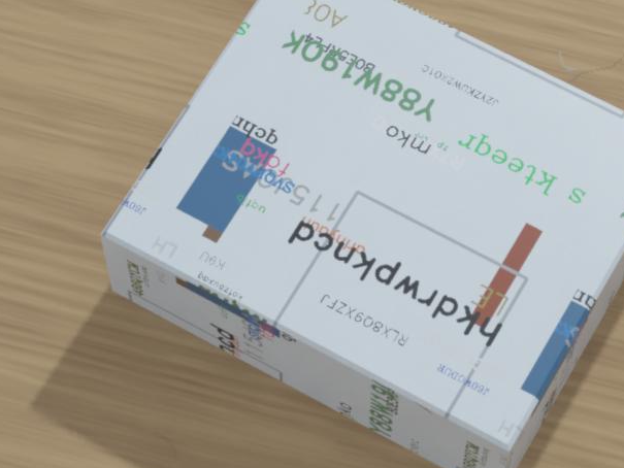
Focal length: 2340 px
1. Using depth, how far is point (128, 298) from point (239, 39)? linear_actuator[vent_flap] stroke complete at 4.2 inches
Just about 2.1 inches.
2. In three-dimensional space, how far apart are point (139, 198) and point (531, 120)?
2.9 inches or so.
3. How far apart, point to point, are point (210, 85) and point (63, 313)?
I'd say 2.1 inches.
